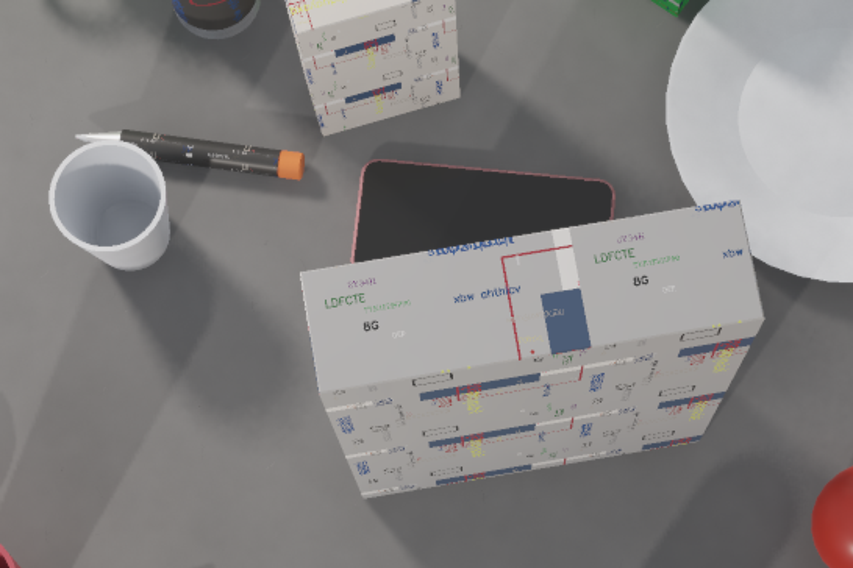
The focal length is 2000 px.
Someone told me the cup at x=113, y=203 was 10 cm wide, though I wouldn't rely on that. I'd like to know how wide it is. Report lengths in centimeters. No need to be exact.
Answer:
8 cm
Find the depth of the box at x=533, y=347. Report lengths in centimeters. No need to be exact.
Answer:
91 cm
